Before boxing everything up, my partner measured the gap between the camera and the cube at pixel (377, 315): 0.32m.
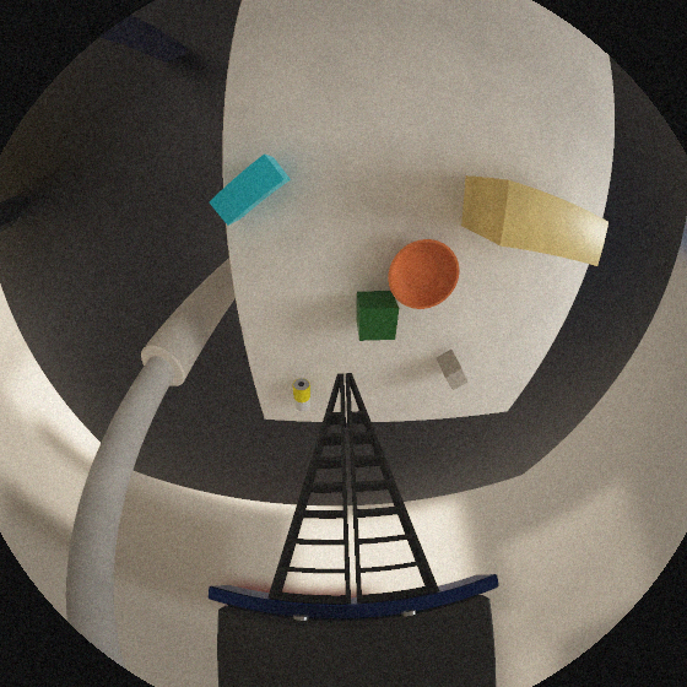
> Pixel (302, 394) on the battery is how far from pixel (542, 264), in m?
Straight line: 0.509m.
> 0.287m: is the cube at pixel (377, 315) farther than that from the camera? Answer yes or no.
yes
